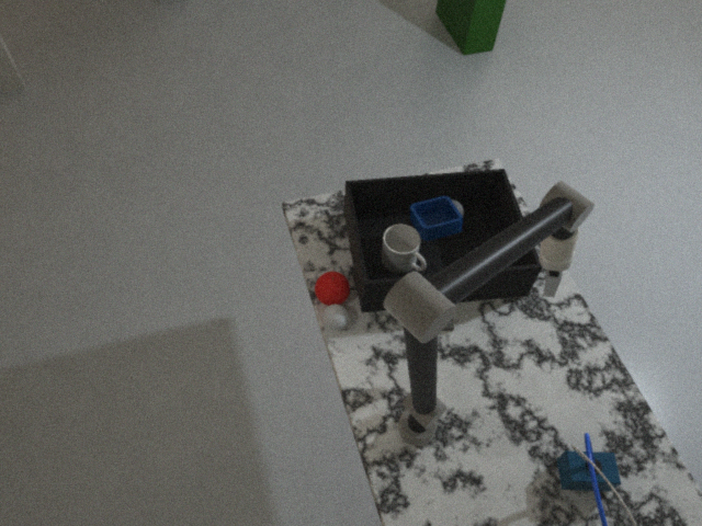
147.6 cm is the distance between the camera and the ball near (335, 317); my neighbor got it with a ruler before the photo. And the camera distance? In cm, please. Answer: 147.6 centimetres.
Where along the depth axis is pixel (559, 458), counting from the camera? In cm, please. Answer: 133.7 centimetres.
